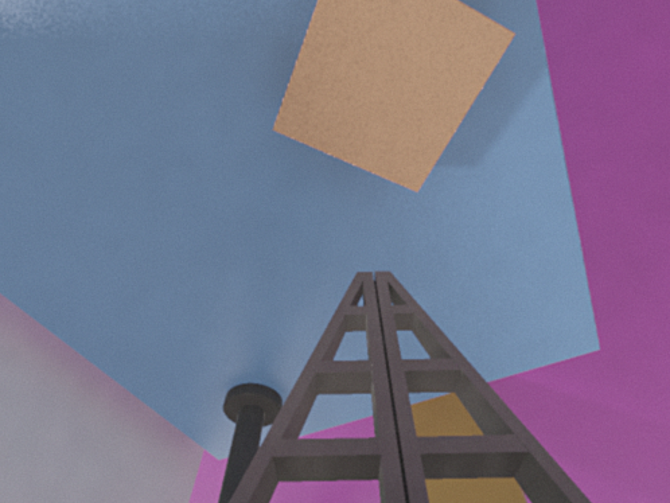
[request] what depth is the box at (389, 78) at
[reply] Close to 0.282 m.
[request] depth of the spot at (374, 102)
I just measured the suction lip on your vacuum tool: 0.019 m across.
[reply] I'd say 0.292 m.
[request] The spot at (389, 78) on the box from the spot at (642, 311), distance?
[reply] About 1.507 m apart.
